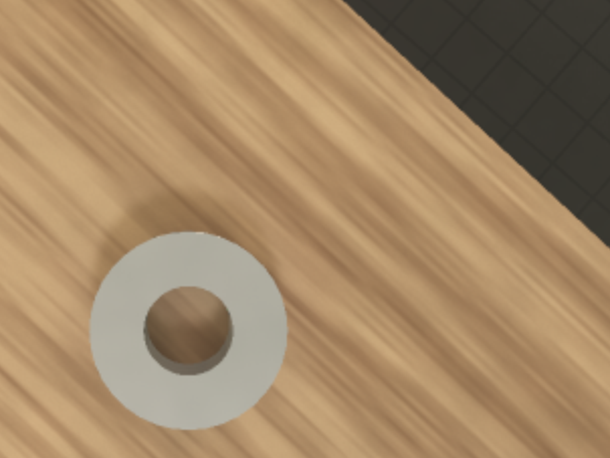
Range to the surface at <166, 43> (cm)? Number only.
24.7
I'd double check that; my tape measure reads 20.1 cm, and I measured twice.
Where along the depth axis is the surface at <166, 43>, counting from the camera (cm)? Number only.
20.1
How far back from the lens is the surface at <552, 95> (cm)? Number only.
22.5
